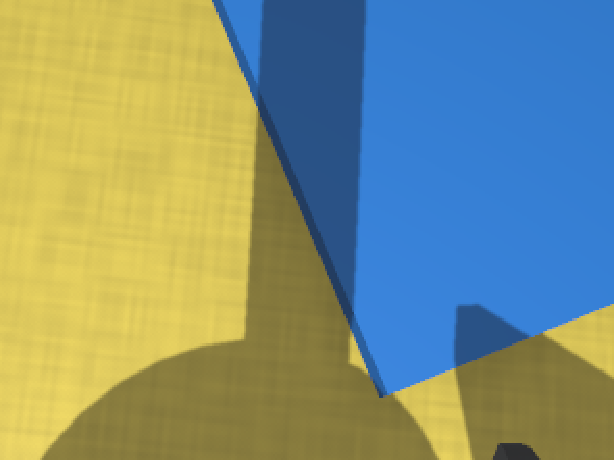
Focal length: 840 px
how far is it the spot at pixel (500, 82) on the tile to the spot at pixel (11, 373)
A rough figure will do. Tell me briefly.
Roughly 0.11 m.
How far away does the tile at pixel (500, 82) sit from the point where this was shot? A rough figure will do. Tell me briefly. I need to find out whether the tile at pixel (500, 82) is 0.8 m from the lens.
Roughly 0.17 m.
